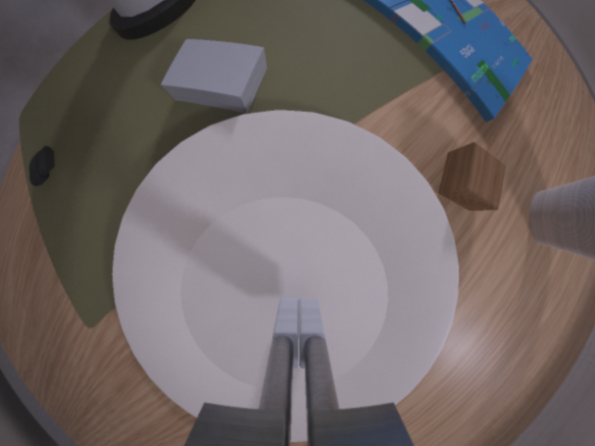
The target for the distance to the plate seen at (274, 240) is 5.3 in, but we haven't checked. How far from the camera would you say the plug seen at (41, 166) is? Roughly 4.8 in.
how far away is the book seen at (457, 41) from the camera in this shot Roughly 5.3 in.
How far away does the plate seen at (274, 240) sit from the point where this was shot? Roughly 5.5 in.
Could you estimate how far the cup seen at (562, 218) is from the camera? Roughly 4.3 in.
